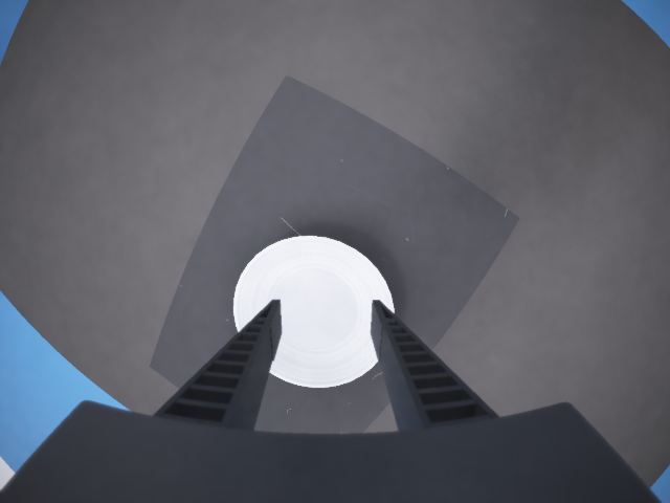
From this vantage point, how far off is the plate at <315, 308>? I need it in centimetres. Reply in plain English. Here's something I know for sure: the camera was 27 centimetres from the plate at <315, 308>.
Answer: The answer is 27 centimetres.
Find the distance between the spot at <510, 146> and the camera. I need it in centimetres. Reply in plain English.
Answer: 23 centimetres.
